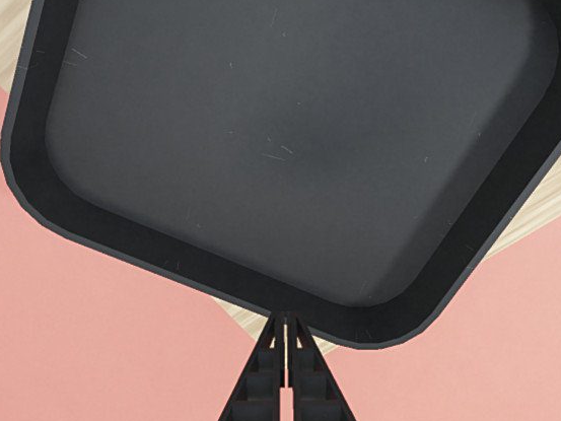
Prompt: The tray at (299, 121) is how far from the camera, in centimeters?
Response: 27.5 centimetres

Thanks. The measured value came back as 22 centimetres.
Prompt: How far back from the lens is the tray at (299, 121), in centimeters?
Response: 22 centimetres

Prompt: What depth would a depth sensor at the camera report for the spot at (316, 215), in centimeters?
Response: 24.1 centimetres

